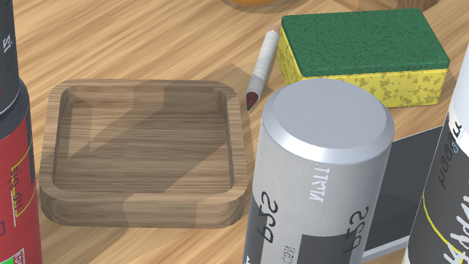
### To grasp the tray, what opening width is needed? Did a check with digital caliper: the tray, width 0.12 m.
You said it's 0.12 m.

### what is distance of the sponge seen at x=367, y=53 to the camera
The camera is 0.61 m from the sponge seen at x=367, y=53.

